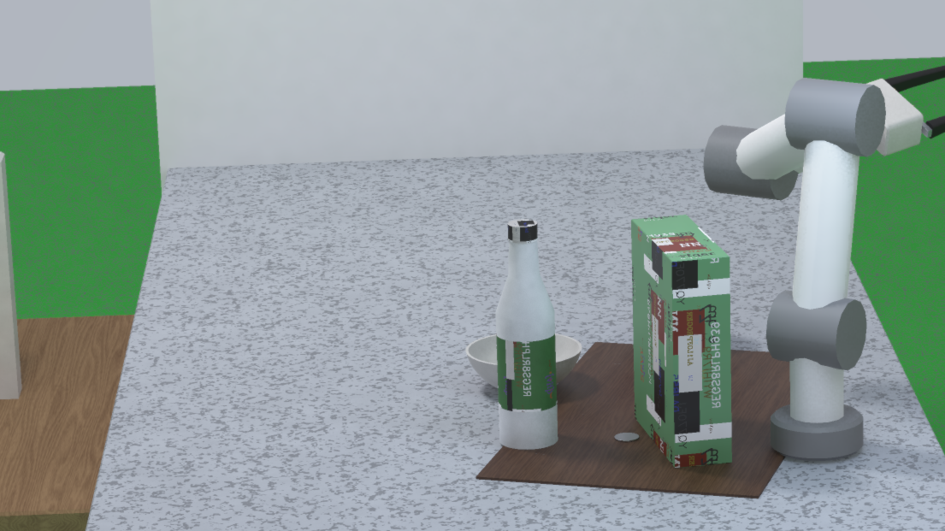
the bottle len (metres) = 0.24
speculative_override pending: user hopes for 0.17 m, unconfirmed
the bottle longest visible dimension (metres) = 0.24
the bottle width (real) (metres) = 0.06
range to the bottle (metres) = 3.54
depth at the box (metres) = 3.46
